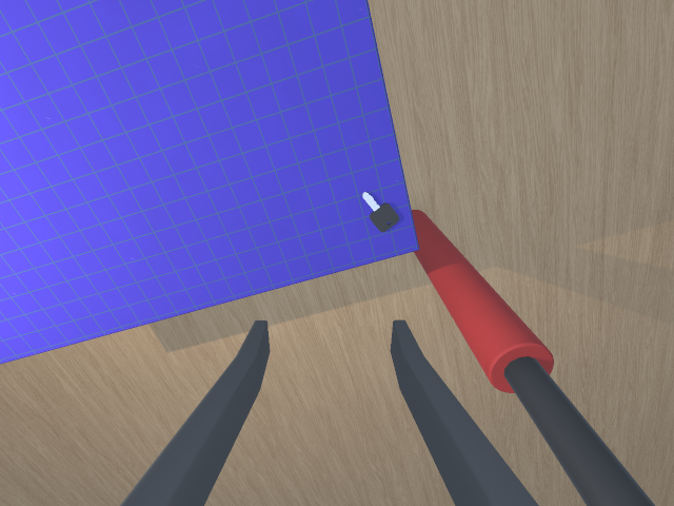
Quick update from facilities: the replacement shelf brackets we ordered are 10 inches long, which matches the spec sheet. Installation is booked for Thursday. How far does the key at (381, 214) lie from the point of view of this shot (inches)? 14.8 inches
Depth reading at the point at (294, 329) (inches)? 46.4 inches
